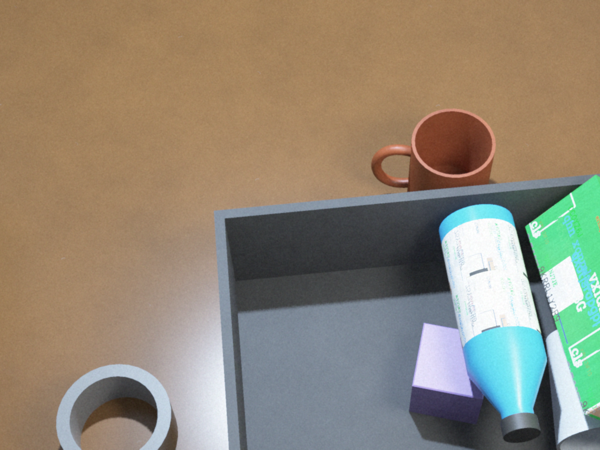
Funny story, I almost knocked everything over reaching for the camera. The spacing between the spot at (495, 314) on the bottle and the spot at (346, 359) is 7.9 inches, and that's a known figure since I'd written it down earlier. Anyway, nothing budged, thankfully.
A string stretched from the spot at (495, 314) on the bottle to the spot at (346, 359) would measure 7.9 inches.
